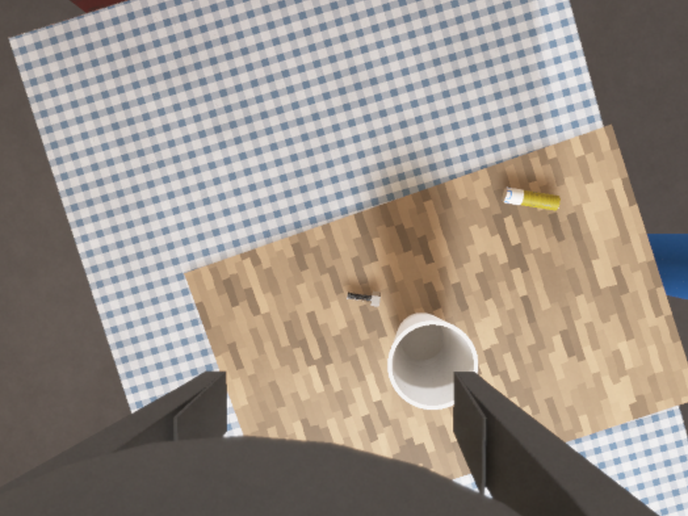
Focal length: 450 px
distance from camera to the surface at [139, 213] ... 45.2 centimeters
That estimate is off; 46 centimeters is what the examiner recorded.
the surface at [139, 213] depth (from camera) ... 46 centimeters
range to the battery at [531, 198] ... 41.2 centimeters
